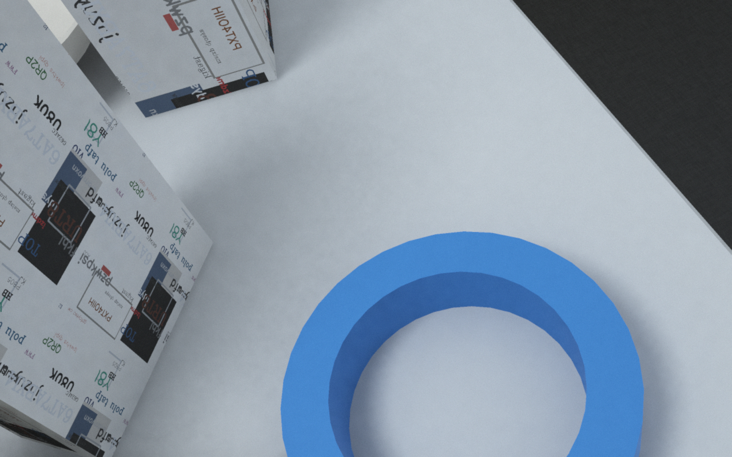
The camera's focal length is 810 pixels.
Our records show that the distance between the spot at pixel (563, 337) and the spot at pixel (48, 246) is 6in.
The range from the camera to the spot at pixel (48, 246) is 9in.
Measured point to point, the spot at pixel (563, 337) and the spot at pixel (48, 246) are 6in apart.
